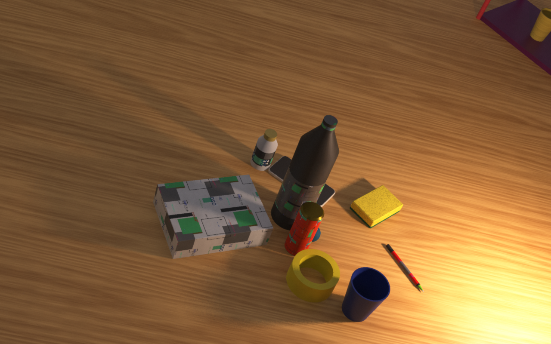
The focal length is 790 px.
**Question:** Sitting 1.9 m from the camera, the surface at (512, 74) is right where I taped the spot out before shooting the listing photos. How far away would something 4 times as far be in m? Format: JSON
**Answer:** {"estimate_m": 7.6}

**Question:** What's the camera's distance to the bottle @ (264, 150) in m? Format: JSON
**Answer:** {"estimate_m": 1.42}

